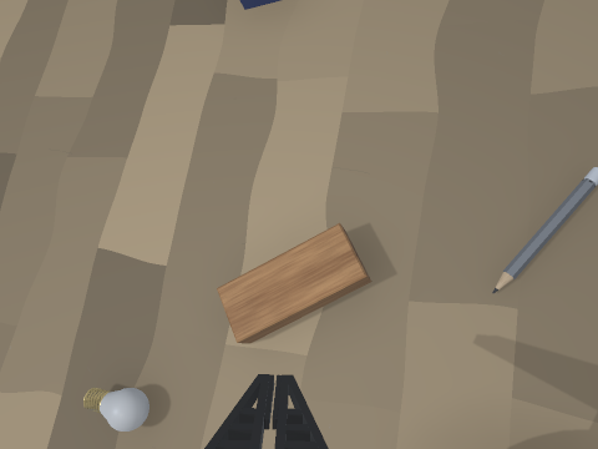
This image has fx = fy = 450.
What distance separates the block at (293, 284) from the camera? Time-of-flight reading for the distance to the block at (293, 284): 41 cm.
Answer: 41 cm
